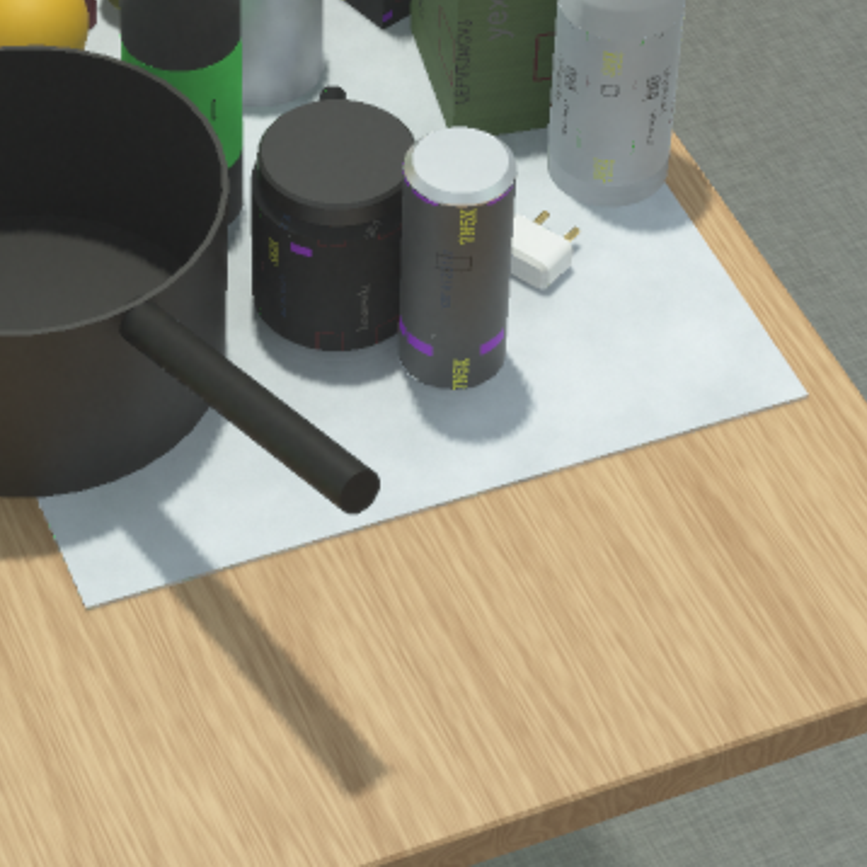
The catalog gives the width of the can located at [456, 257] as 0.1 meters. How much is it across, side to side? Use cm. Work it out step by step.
True size ≈ 10.0 cm (as stated)
So the width is 10.0 cm.
